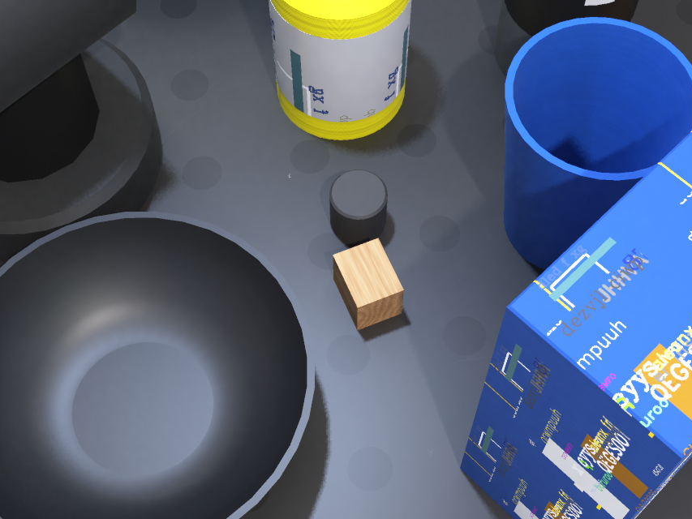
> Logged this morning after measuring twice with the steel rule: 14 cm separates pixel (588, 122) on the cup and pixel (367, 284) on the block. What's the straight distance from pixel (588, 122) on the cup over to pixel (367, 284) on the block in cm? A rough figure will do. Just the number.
14
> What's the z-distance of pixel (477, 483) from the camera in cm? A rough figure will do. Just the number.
54
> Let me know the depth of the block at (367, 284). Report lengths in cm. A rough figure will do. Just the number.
56
